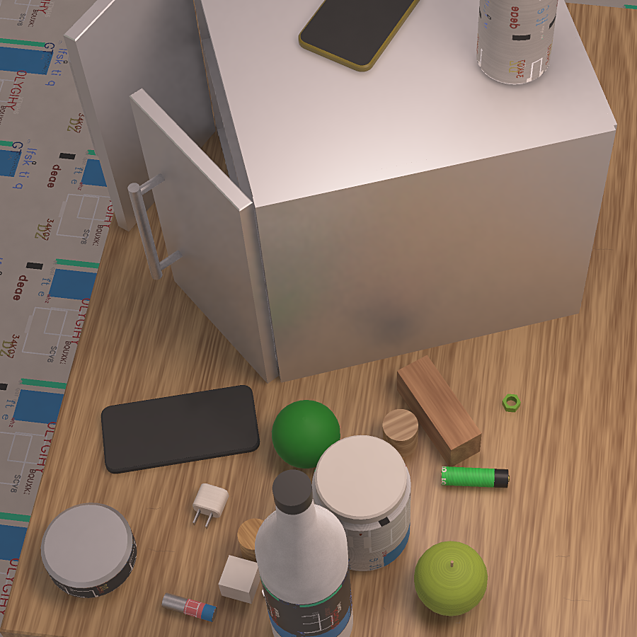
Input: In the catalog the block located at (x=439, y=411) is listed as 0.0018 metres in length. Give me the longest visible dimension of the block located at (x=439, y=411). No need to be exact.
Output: 0.0018 metres can't be right. It looks like about 0.1 metres.
